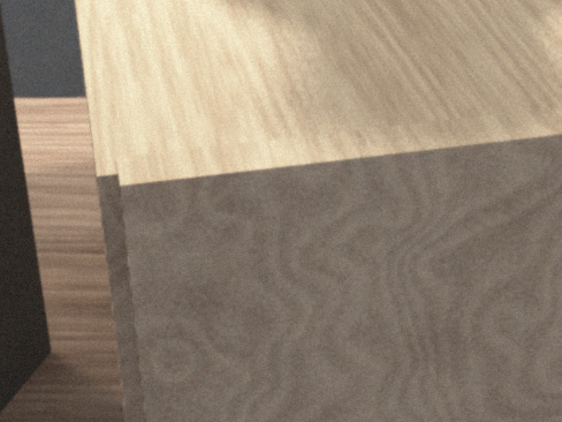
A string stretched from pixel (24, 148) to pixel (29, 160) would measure 0.7 inches.
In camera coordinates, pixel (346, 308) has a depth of 9.2 inches.
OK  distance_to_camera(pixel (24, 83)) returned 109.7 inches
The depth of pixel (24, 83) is 109.7 inches.
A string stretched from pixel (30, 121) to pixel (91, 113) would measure 24 inches.
